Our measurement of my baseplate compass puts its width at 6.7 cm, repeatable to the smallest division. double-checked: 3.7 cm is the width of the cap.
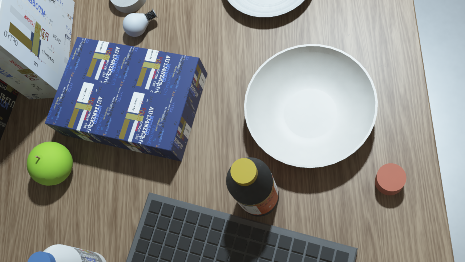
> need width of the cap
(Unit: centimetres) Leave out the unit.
3.7
